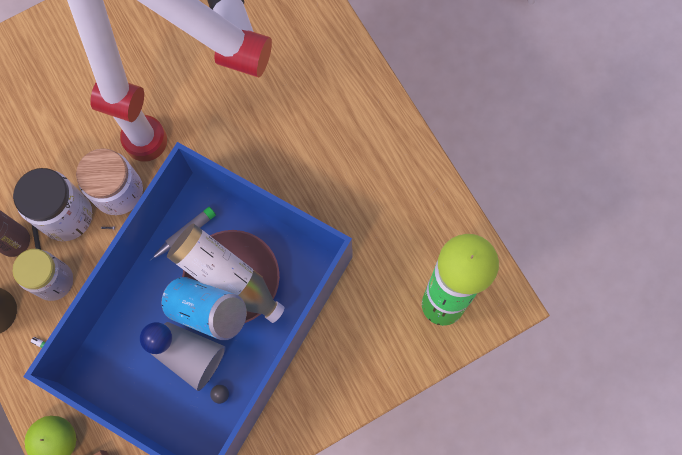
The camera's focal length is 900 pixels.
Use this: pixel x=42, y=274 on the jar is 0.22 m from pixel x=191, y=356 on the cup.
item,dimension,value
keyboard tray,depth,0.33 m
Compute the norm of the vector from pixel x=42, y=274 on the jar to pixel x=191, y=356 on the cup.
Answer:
0.22 m
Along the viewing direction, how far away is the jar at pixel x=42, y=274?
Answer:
about 1.17 m
